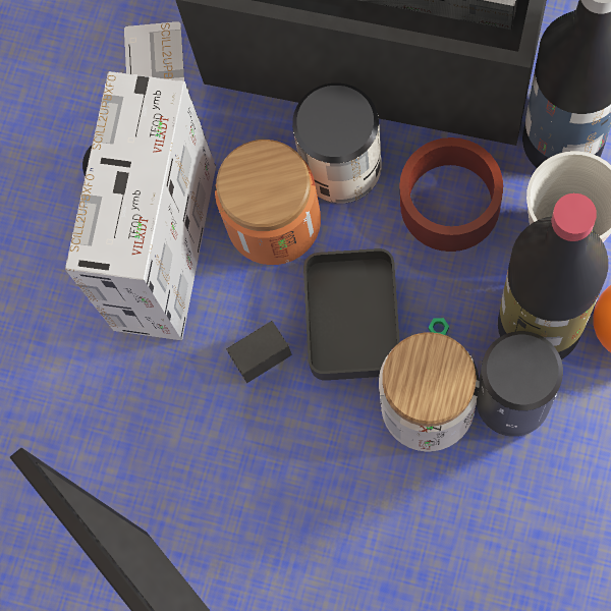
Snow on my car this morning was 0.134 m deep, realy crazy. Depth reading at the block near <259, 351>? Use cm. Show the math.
Actual size ≈ 4.7 cm
Opposite edges: (237, 365), (282, 337)
Size in pixels = √((282 − 237)² + (365 − 337)²) = 53 px
Focal length ≈ 1460 px
Distance from the camera = focal length × actual size ÷ size in pixels = 1460 × 4.7 ÷ 53 = 129.5 cm
